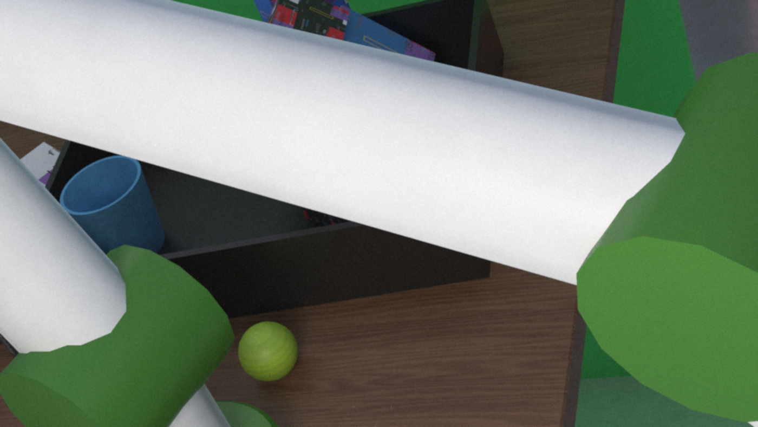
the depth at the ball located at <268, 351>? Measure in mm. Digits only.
1008
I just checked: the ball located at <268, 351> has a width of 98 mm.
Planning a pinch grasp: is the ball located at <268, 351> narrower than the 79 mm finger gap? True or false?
false
